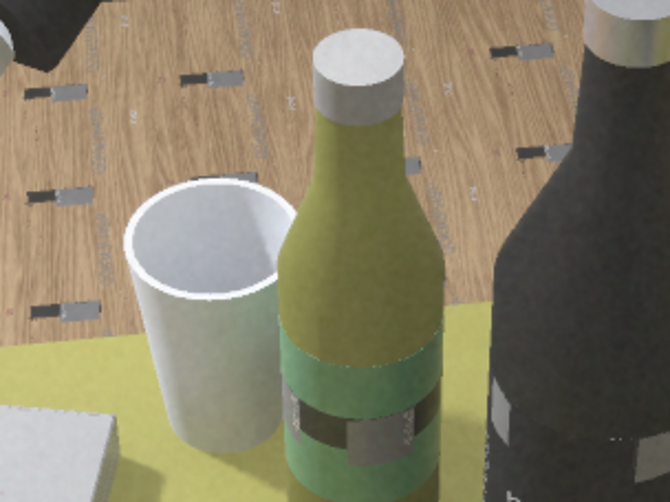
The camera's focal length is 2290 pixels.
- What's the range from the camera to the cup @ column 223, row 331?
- 87.5 cm
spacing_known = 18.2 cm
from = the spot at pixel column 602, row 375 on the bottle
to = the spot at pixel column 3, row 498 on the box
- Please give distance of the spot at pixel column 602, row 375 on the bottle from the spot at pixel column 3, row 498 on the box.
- 18.2 cm
